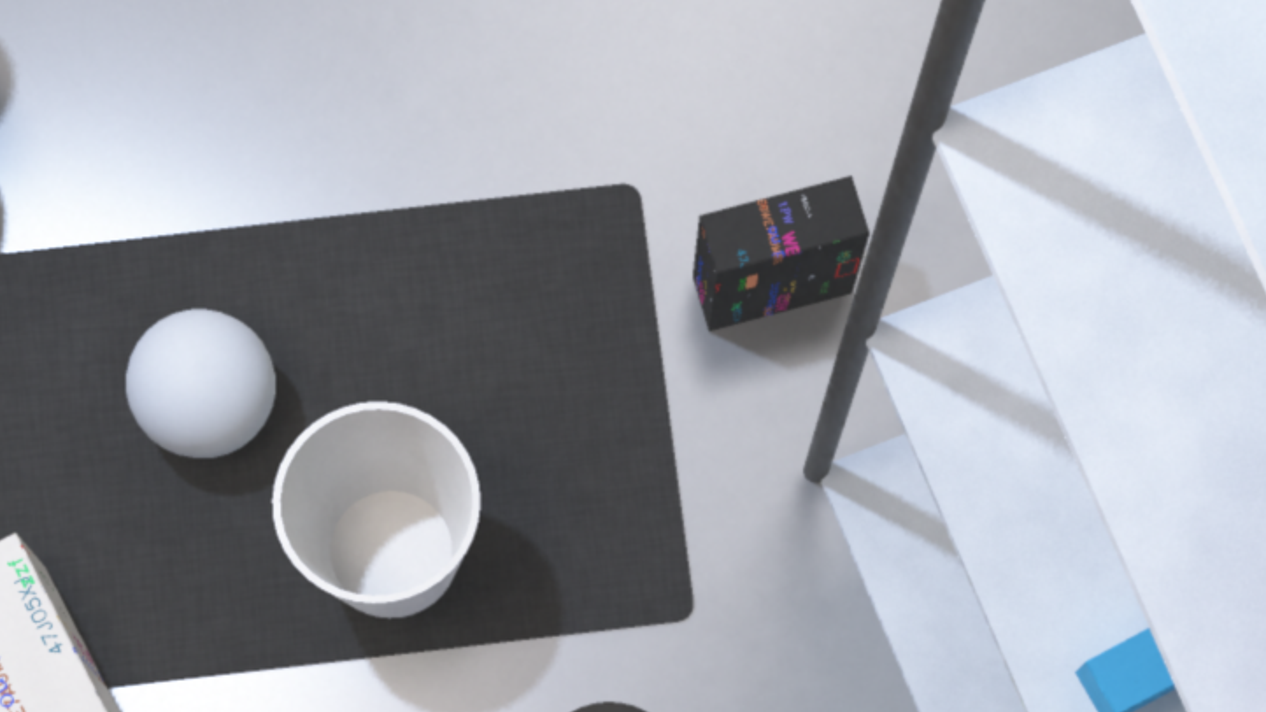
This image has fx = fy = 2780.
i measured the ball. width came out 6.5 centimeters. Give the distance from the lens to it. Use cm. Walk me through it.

Real size ≈ 6.5 cm (as stated)
Endpoints: (127, 384), (274, 384)
Apparent size = 274 − 127 = 147 px
Distance = focal length × real size / apparent size = 2780 × 6.5 / 147 = 122.9 cm
